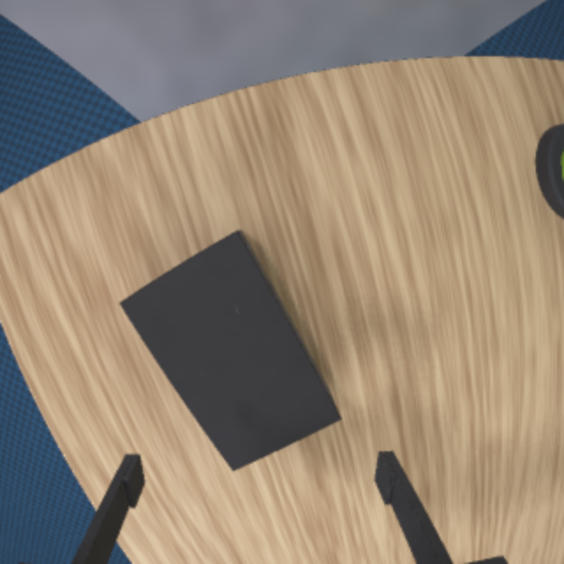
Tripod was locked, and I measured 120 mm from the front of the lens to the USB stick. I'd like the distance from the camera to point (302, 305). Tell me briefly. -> Estimated at 289 mm.
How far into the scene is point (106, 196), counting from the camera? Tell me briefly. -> Close to 269 mm.
